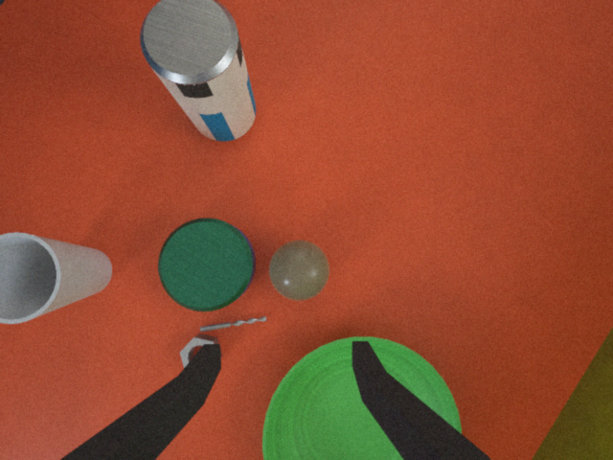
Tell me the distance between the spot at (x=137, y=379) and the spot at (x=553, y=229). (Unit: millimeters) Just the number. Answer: 449
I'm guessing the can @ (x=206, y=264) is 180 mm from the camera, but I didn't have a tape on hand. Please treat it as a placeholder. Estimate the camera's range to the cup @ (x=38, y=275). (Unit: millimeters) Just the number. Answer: 292
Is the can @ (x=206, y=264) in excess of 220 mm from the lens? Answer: yes
